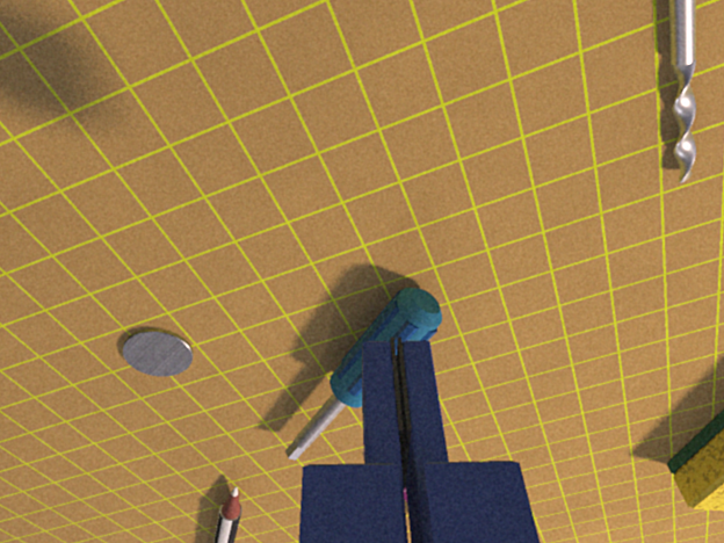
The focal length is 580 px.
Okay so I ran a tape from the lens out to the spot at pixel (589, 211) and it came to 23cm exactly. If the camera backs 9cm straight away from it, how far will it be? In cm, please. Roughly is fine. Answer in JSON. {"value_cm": 32}
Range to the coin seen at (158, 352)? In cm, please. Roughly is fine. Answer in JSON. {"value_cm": 26}
